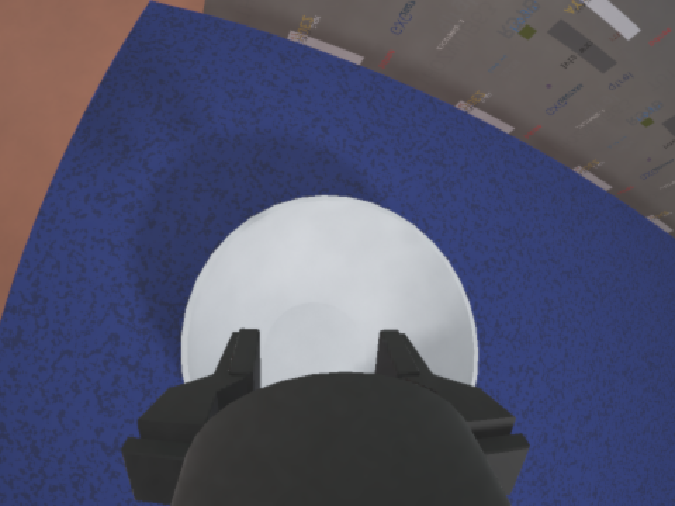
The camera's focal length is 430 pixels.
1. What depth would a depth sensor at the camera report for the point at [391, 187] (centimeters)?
32.9
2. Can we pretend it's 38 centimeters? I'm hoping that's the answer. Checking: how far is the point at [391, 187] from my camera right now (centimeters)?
32.9
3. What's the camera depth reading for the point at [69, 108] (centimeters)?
101.1
